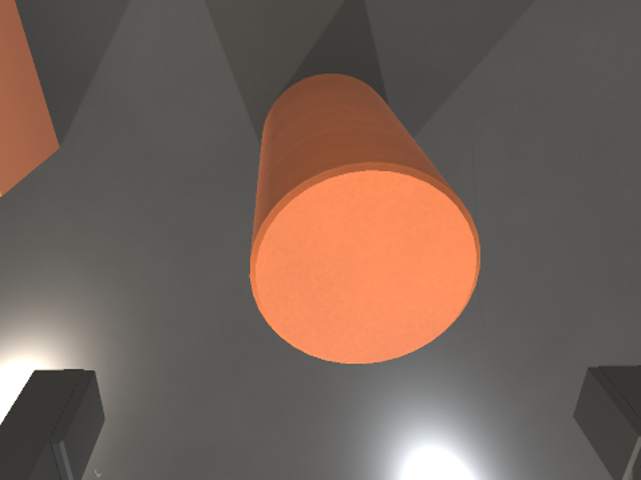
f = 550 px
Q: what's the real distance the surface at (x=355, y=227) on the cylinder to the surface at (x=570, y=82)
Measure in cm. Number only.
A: 11.1
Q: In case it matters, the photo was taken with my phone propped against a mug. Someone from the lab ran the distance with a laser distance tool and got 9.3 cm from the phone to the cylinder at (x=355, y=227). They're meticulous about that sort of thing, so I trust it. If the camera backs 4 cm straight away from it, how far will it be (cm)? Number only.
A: 13.3
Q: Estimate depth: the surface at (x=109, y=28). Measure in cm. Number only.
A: 15.3
